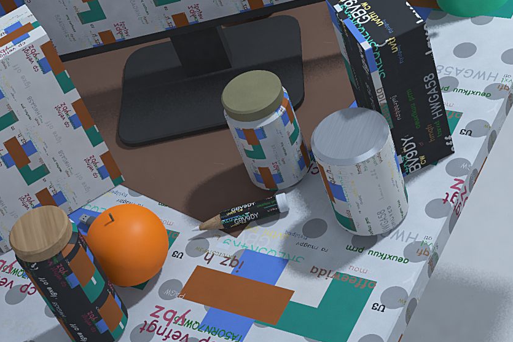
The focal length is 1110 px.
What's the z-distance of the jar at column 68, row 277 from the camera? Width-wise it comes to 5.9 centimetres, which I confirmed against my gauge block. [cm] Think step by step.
Real size ≈ 5.9 cm, as given
Edge pixels: (42, 296), (96, 259)
Size in pixels = √((96 - 42)² + (296 - 259)²) = 65 px
Distance = focal length × real size / size in pixels = 1110 × 5.9 / 65 = 100.8 cm
